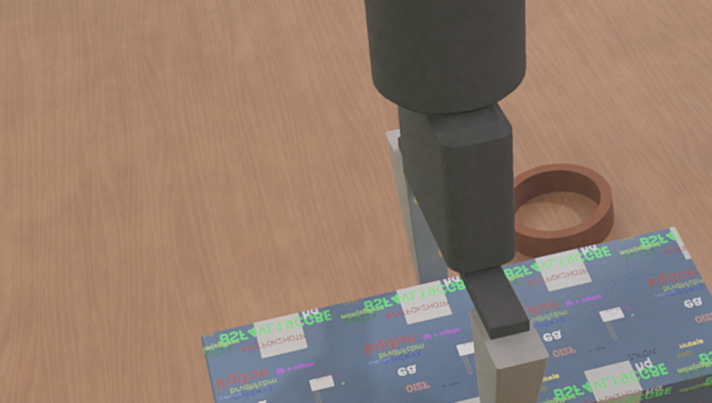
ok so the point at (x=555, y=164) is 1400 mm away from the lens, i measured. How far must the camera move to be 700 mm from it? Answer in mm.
700
